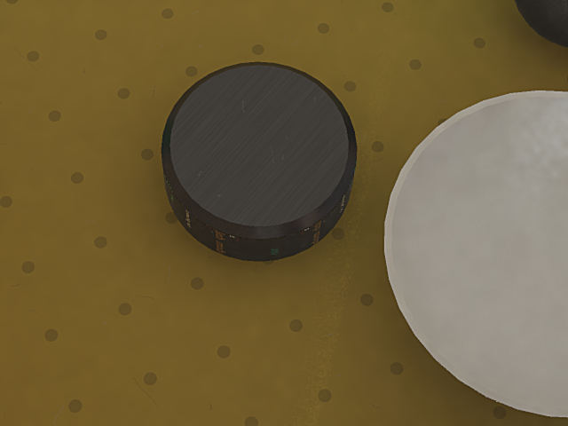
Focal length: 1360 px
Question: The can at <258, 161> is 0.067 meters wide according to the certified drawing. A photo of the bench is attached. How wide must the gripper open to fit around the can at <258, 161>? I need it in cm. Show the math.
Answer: True size ≈ 6.7 cm (your figure)
So the width is 6.7 cm.
